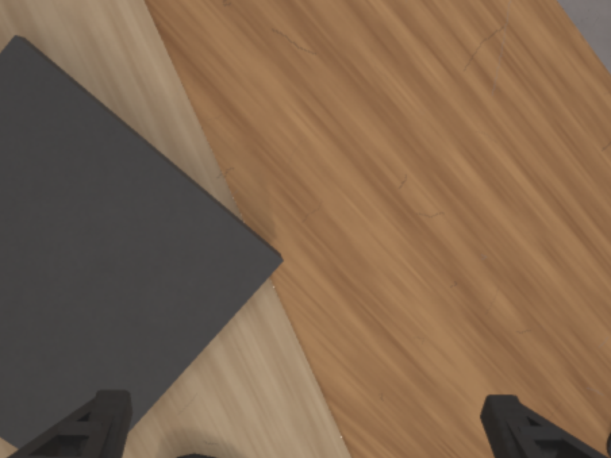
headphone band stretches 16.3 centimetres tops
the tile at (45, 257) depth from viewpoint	16.3 centimetres
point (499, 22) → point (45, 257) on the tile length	15 centimetres
